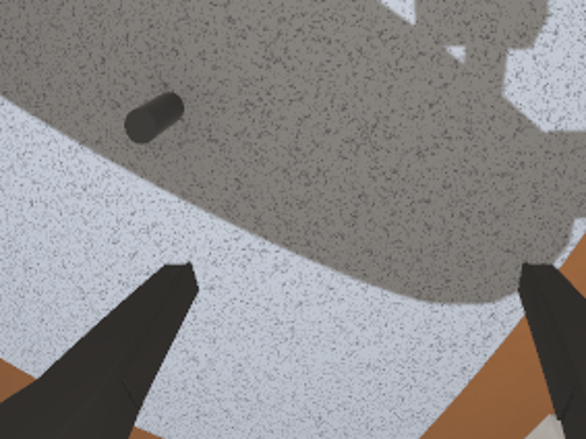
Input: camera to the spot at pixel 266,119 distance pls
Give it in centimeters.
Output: 20.4
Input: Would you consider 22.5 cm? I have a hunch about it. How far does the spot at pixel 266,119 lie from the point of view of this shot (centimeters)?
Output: 20.4
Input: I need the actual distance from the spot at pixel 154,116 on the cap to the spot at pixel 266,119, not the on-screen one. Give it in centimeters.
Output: 5.1
